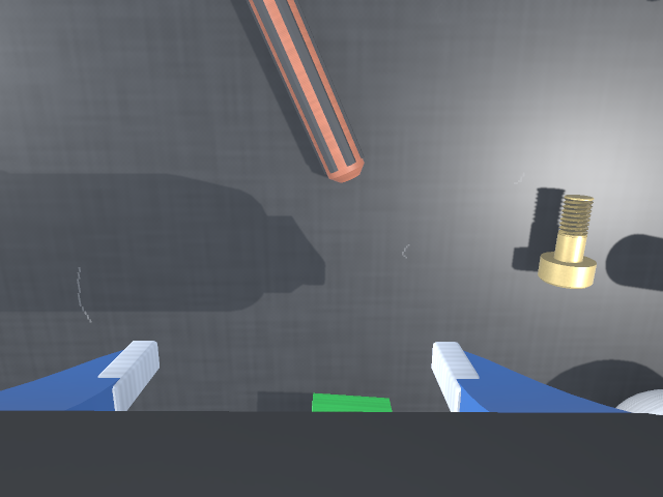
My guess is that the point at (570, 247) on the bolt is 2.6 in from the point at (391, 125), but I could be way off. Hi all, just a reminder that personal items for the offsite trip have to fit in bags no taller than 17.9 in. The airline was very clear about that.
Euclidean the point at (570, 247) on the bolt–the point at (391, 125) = 3.1 in.
